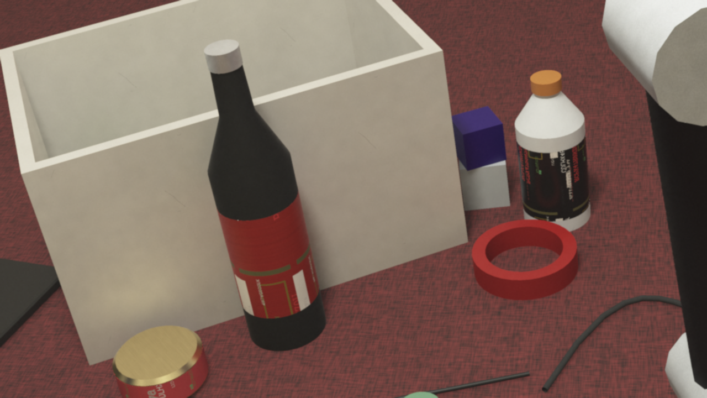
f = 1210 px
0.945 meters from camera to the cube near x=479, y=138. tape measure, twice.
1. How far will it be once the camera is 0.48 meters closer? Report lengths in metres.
0.465 meters.
